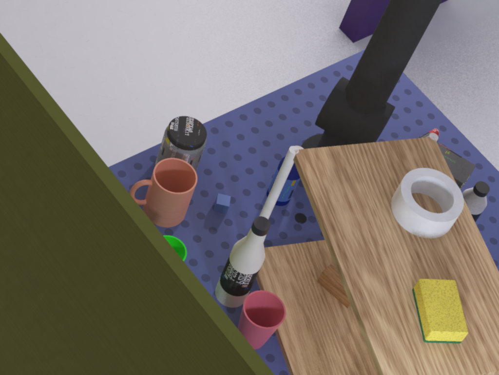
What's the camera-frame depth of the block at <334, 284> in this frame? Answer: 2.19 m
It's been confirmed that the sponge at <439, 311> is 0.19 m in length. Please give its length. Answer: 0.19 m
